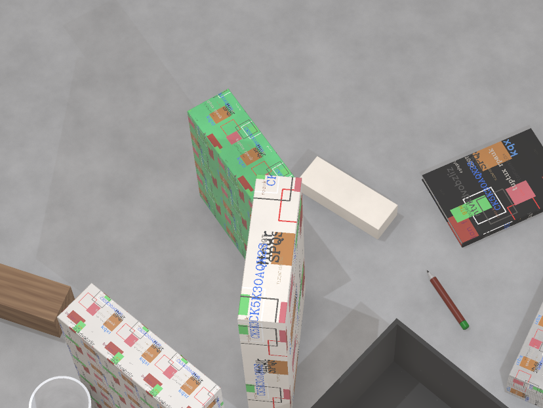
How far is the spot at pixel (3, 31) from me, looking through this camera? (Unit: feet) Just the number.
8
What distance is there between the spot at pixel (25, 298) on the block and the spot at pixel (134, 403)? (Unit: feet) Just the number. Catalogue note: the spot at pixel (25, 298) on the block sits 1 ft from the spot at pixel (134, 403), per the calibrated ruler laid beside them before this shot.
1
